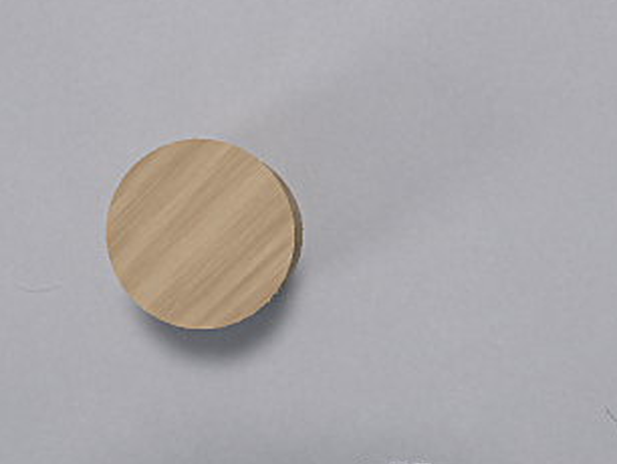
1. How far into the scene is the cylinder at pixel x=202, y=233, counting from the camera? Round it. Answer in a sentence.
The z-distance from the camera to the cylinder at pixel x=202, y=233 is 15 cm.
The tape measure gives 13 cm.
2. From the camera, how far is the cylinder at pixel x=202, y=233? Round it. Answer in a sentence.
The cylinder at pixel x=202, y=233 has a depth from the camera of 13 cm.
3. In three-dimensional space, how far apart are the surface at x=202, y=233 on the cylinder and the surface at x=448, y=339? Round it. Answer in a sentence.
The segment joining the surface at x=202, y=233 on the cylinder and the surface at x=448, y=339 has a length of 5 cm.
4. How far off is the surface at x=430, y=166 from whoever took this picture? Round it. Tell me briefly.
The surface at x=430, y=166 is at a depth of 15 cm.
